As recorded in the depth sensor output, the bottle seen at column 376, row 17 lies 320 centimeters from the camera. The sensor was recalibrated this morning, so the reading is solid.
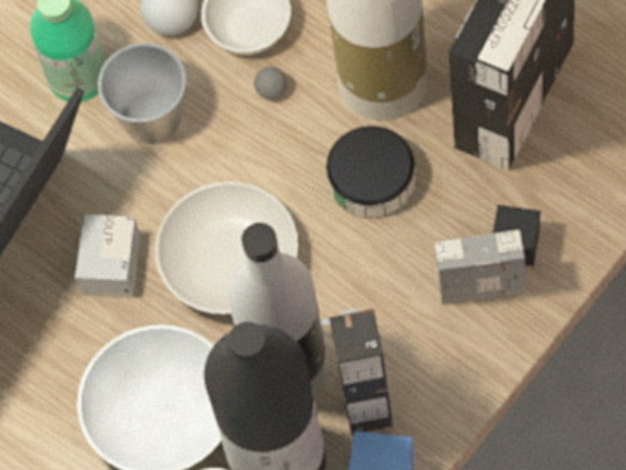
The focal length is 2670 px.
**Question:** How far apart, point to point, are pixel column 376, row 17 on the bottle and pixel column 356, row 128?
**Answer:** It comes to 25 centimeters.

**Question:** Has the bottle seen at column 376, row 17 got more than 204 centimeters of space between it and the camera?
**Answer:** Yes

